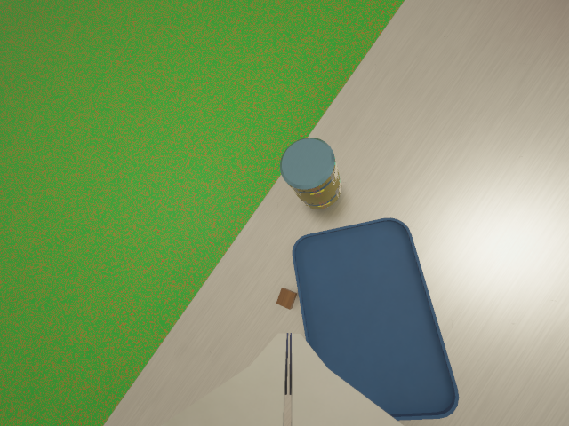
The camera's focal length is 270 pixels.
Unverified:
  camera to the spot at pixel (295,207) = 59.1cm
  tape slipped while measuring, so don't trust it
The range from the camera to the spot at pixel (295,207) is 45.5cm.
